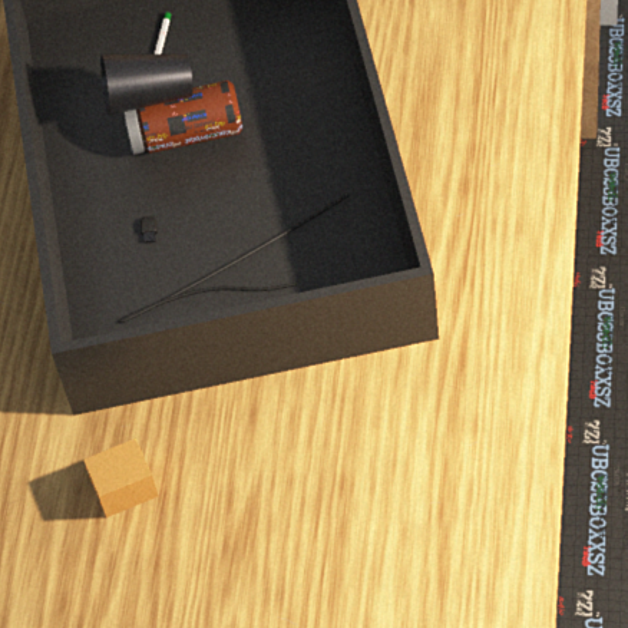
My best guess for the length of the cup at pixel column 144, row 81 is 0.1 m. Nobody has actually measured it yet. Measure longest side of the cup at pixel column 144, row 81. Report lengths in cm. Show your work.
Depth ≈ 229.8 cm
Edge pixels: (102, 85), (190, 76)
Size in pixels = √((190 − 102)² + (85 − 76)²) = 88 px
Focal length ≈ 2050 px
Actual size = depth × size in pixels ÷ focal length = 229.8 × 88 ÷ 2050 = 9.9 cm
